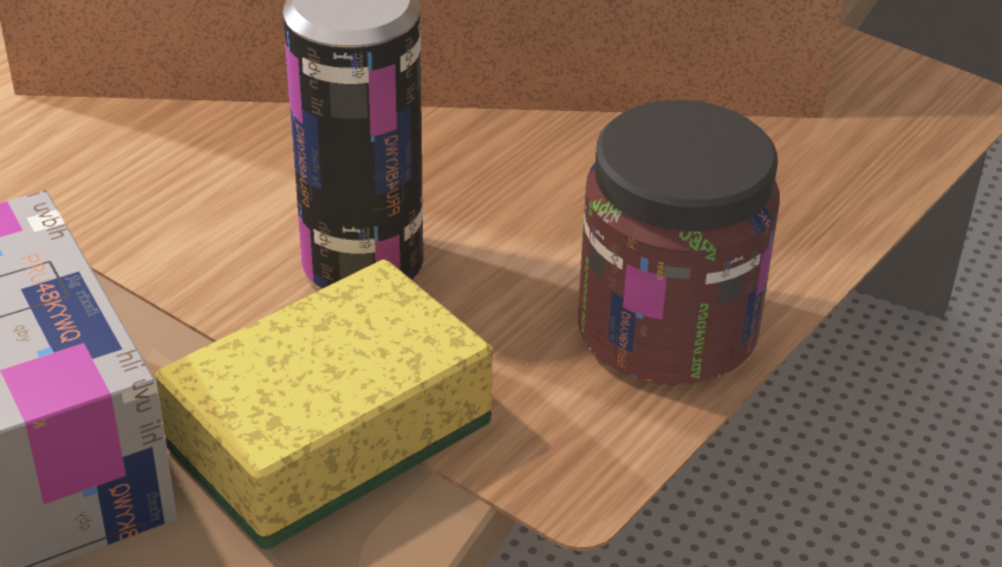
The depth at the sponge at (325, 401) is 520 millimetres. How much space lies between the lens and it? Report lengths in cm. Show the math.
Depth = 52.0 cm (as stated)
No estimate is needed, so the answer is 52.0 cm.
